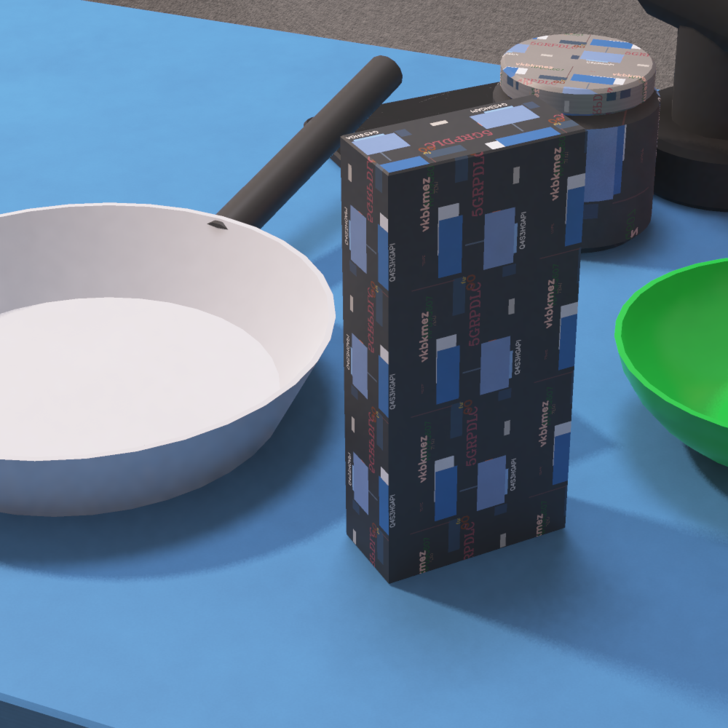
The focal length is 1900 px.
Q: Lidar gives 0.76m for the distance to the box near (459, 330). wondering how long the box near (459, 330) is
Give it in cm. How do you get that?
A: Distance from the camera = 76.0 cm (from the question)
Endpoints: (463, 109), (470, 558)
Apparent size = sqrt((470 - 463)^2 + (558 - 109)^2) = 449 px
Real size = distance from the camera * apparent size / focal length = 76.0 * 449 / 1900 = 18.0 cm
